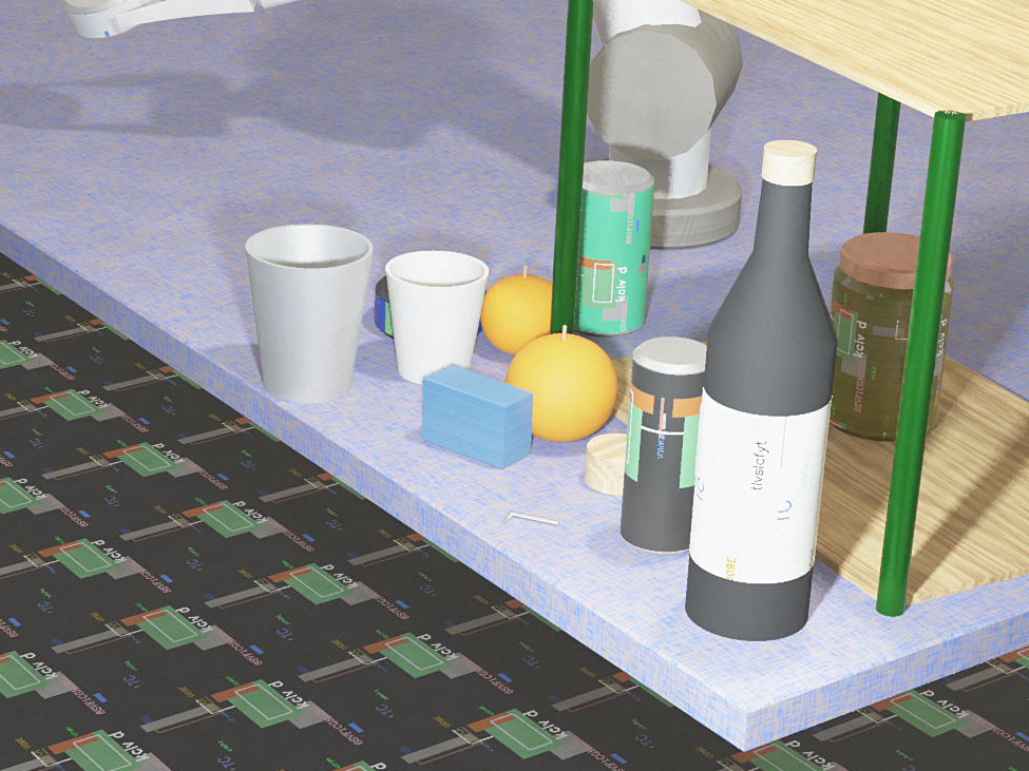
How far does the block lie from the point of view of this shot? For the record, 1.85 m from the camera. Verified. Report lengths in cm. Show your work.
Distance from the camera ≈ 185.0 cm (from the question)
Answer: 185.0 cm
